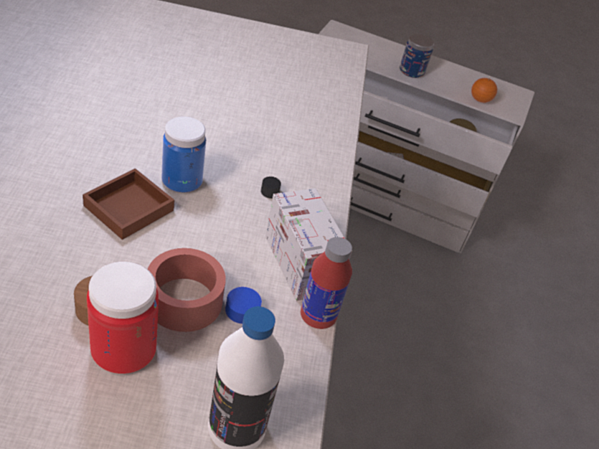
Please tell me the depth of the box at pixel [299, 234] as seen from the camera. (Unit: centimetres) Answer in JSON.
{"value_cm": 91}

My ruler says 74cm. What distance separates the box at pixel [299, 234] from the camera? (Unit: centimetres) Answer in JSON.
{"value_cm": 74}

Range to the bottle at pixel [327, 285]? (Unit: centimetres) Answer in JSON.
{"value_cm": 69.4}

